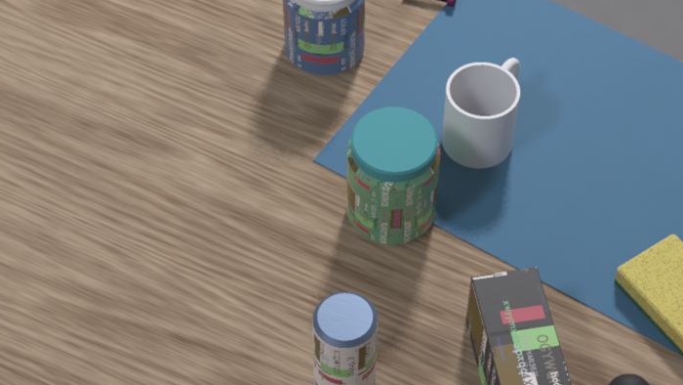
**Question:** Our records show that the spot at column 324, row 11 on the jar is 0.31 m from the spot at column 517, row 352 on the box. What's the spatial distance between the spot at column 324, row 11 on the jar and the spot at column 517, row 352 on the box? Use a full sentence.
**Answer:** In the real scene, the spot at column 324, row 11 on the jar and the spot at column 517, row 352 on the box are separated by 0.31 m, point to point.

